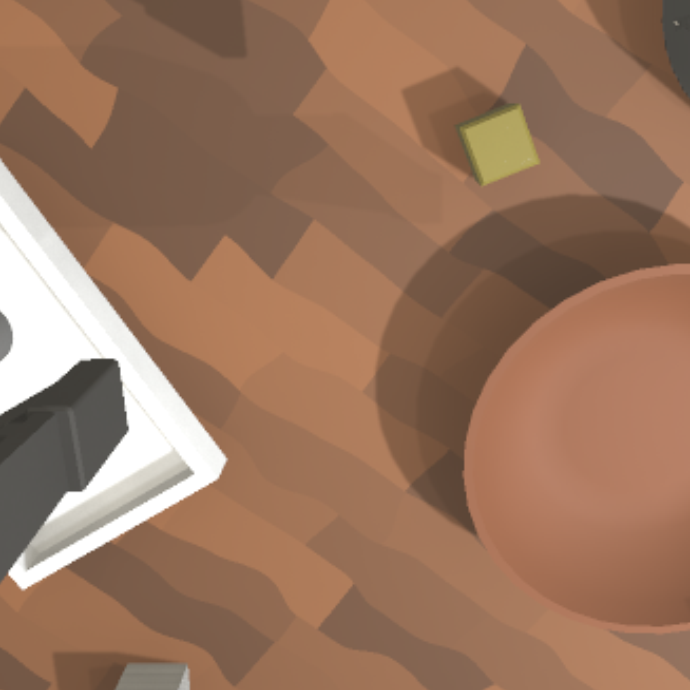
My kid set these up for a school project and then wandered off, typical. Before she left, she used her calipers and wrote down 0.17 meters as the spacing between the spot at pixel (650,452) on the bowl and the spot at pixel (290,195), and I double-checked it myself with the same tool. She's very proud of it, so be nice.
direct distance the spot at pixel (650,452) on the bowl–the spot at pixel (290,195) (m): 0.17
